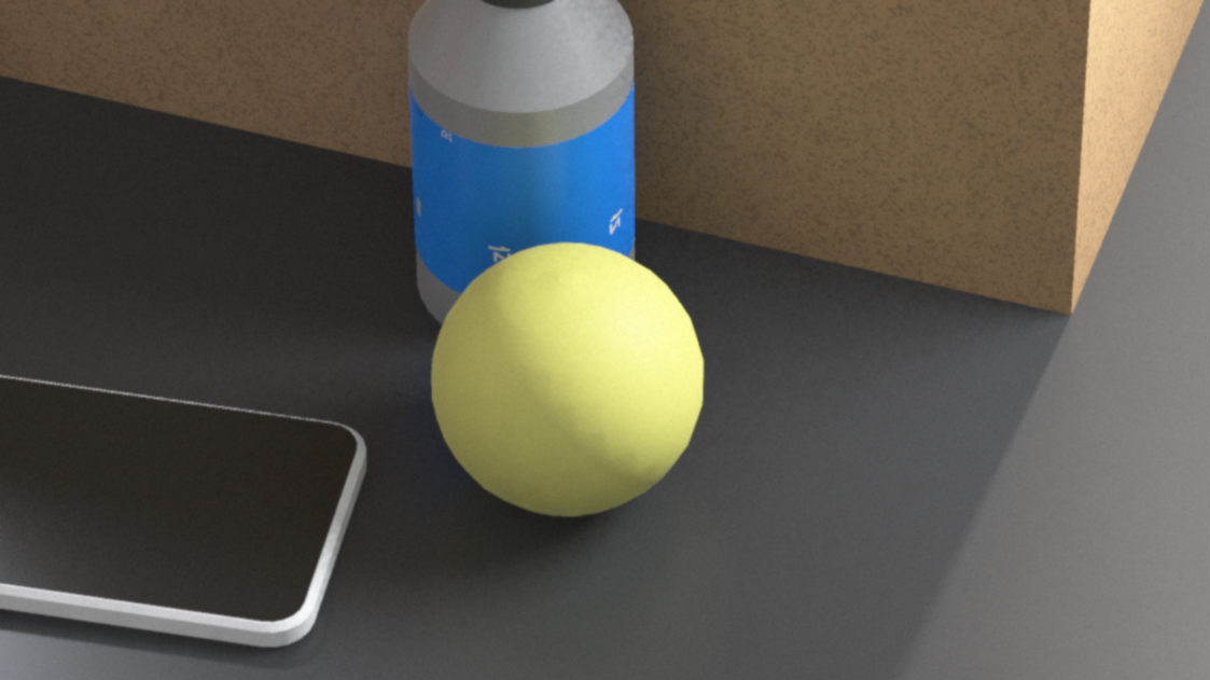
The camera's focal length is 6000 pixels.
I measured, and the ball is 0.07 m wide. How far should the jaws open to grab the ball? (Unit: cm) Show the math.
Actual size = 7.0 cm (from the question)
So the width is 7.0 cm.
